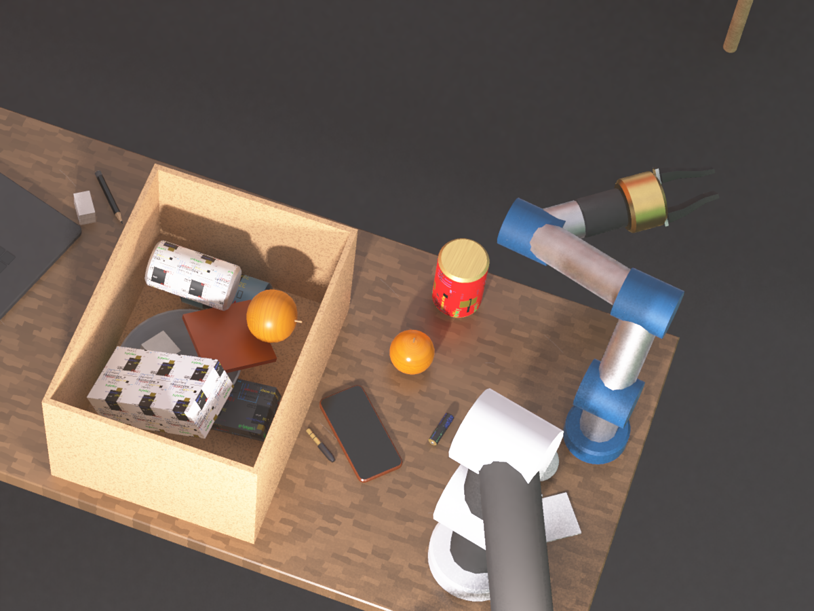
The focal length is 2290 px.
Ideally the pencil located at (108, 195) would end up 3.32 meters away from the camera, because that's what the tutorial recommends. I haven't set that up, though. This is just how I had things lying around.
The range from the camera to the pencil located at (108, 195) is 3.41 meters.
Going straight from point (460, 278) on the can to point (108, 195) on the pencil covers 0.55 meters.
